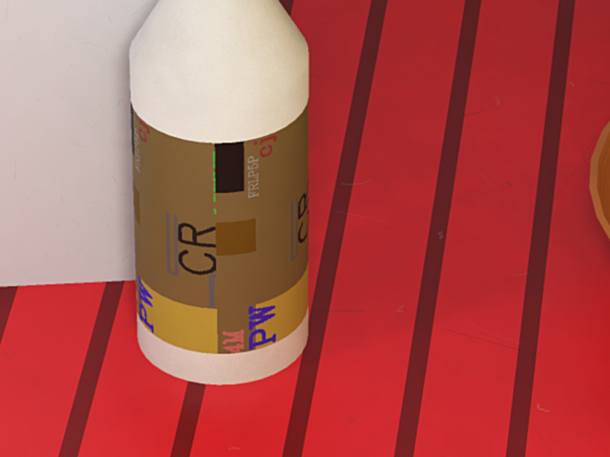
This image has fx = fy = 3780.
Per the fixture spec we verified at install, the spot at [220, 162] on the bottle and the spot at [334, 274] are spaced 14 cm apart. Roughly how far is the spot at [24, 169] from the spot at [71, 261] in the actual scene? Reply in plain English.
5 cm
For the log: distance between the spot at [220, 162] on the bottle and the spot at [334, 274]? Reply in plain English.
You said it's 14 cm.
